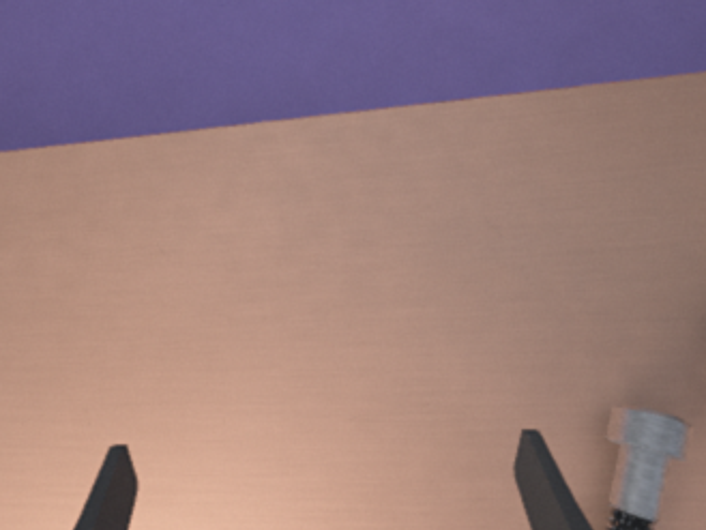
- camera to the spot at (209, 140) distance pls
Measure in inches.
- It's 11.3 inches away.
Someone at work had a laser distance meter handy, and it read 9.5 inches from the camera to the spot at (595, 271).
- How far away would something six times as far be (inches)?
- It works out to 57 inches.
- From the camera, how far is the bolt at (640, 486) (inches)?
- That's 7.9 inches.
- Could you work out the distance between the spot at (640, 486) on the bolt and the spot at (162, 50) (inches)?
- Straight line: 60.1 inches.
